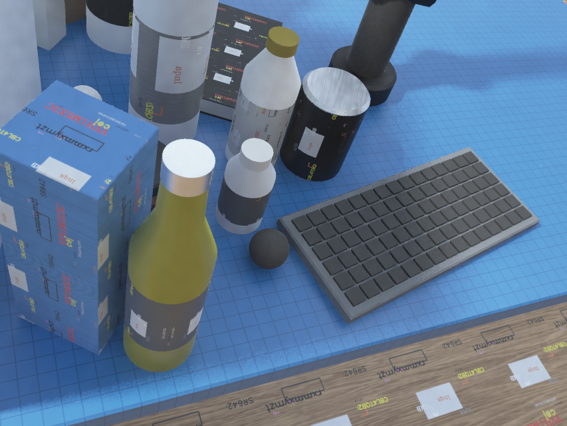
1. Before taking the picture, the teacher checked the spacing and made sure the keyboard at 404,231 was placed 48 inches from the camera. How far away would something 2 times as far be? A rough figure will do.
96 inches
